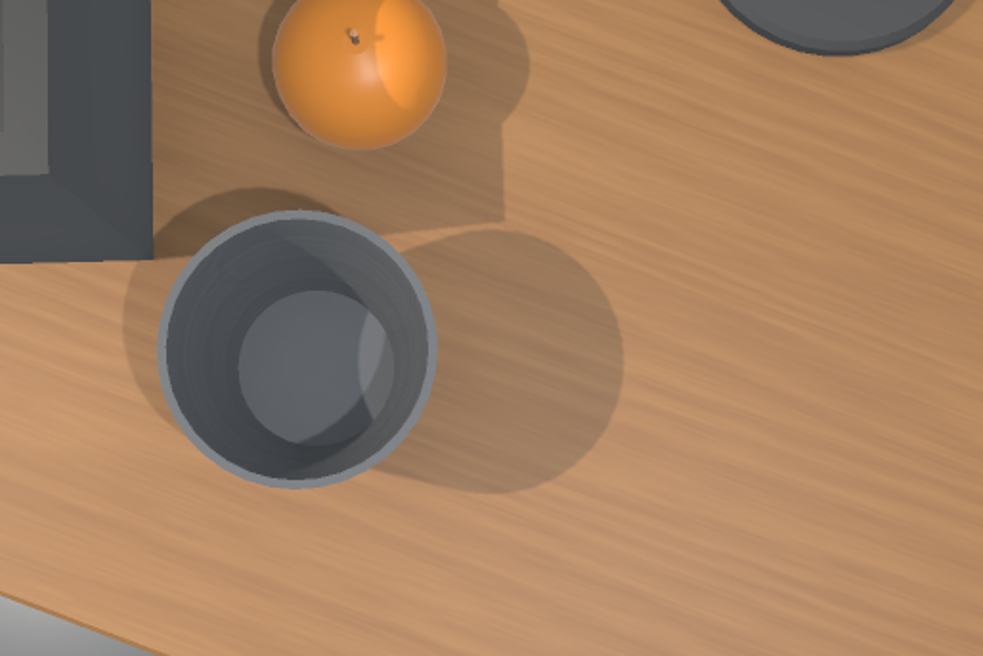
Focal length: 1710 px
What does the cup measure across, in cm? It's about 9.1 centimeters across.
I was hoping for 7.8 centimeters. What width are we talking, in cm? It's about 9.1 centimeters across.
